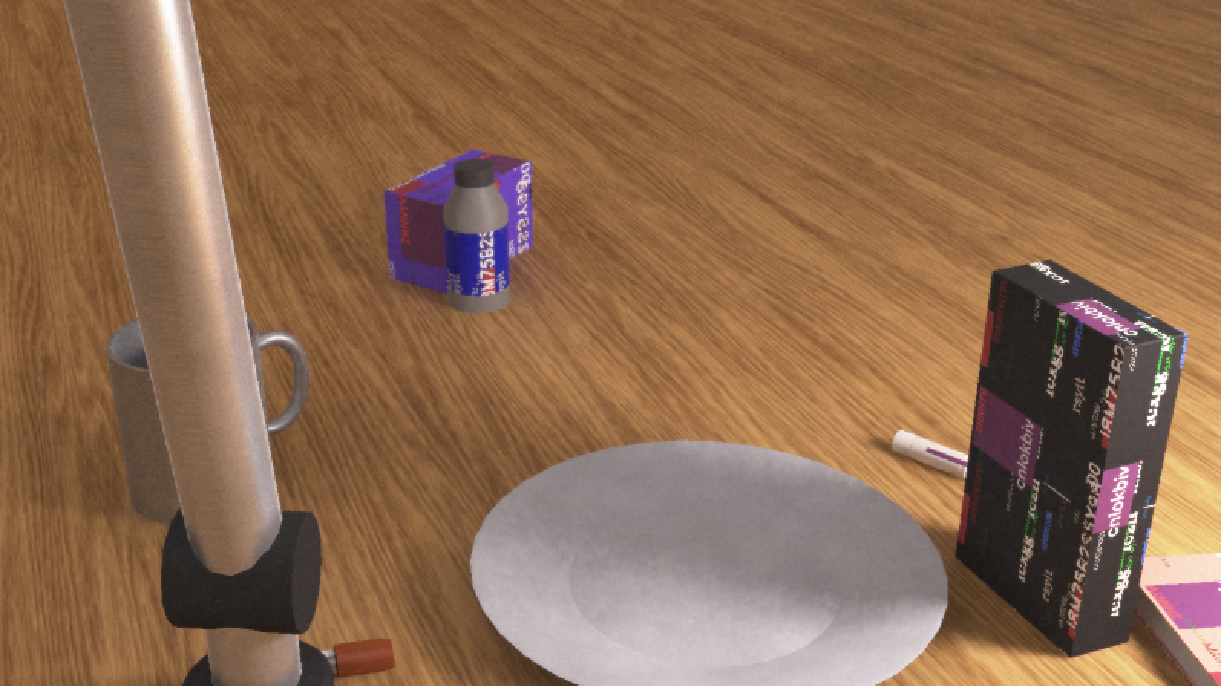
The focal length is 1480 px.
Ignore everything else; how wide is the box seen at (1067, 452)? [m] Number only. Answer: 0.101
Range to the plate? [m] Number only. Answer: 0.811
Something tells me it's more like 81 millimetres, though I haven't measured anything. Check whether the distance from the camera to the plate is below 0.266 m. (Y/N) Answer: N
